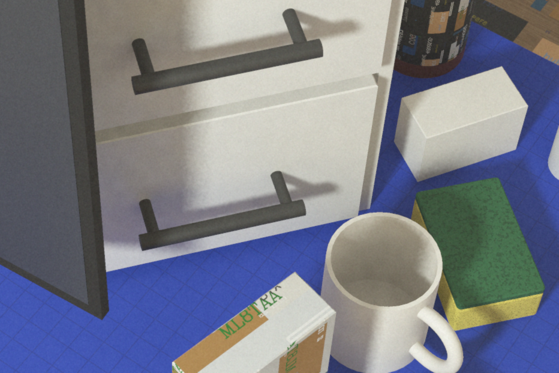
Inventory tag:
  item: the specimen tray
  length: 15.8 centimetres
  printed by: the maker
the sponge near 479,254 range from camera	105.7 centimetres
